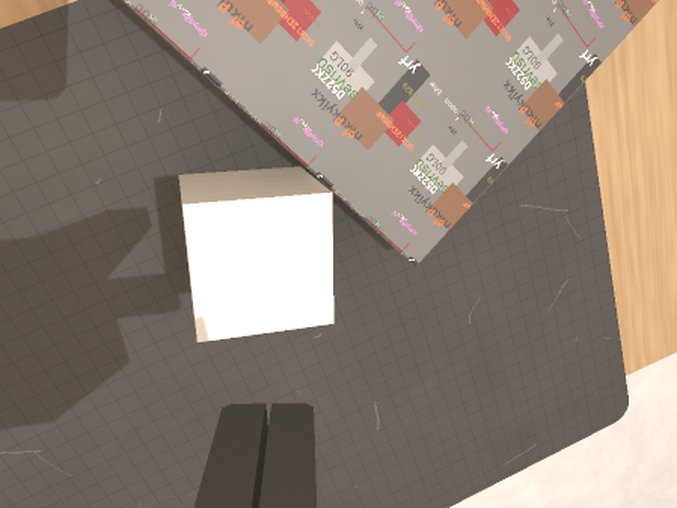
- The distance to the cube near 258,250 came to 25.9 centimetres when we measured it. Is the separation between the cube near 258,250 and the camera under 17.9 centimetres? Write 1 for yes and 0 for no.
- 0
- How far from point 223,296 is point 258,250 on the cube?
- Straight line: 2.7 centimetres.
